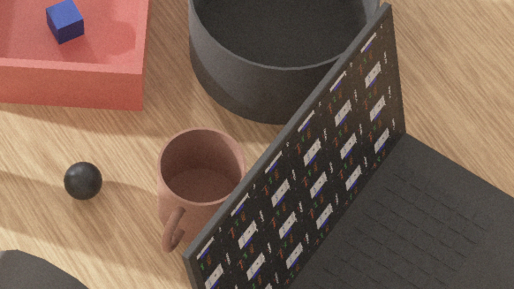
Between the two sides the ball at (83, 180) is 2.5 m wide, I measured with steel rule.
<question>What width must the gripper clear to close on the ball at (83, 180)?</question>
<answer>About 0.04 m, going by the photo. Is 2.5 m a typo?</answer>
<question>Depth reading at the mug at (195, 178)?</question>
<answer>around 1.7 m</answer>
